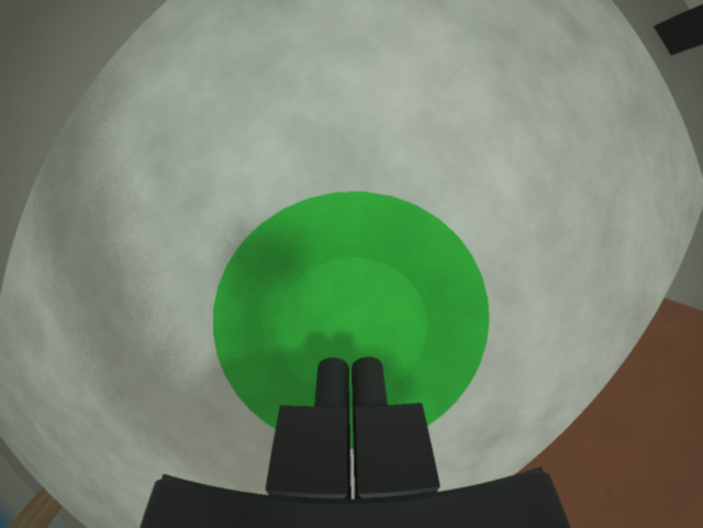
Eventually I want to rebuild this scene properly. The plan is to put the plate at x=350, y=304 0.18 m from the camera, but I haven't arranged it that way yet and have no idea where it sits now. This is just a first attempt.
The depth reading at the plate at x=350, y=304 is 0.164 m.
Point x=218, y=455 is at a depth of 0.183 m.
